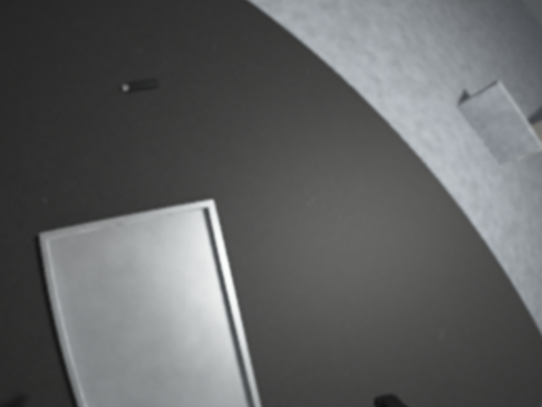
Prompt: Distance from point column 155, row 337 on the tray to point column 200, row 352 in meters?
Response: My estimate is 0.052 metres.

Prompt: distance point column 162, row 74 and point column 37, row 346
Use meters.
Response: Around 0.357 metres, point to point.

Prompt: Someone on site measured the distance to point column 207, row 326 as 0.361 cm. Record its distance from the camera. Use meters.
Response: That 0.361 cm doesn't fit this picture. I'd estimate 0.361 metres.

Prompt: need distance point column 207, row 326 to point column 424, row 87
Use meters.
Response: It comes to 1.629 metres.

